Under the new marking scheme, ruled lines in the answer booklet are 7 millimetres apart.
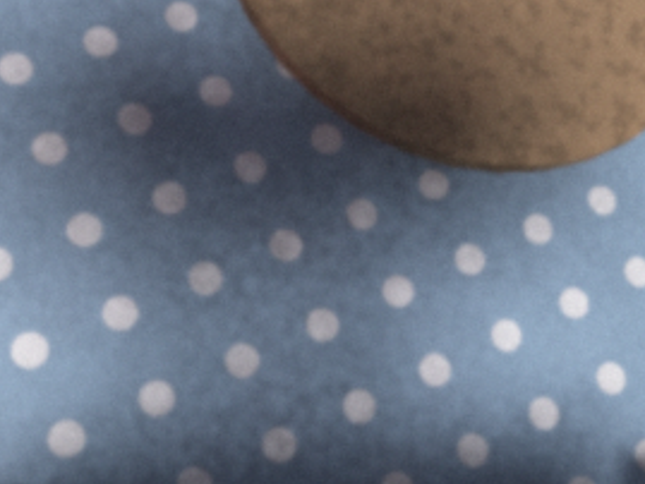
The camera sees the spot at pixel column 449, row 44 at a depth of 172 millimetres.
